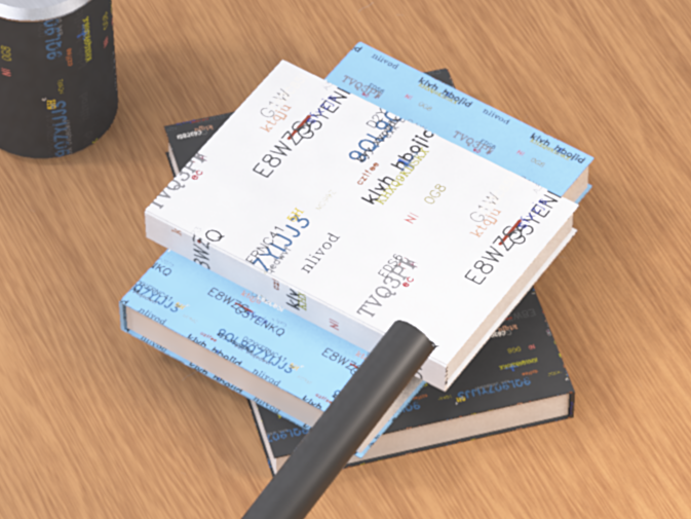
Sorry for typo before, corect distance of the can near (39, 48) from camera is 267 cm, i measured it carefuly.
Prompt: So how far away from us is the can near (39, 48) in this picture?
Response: 267 cm.

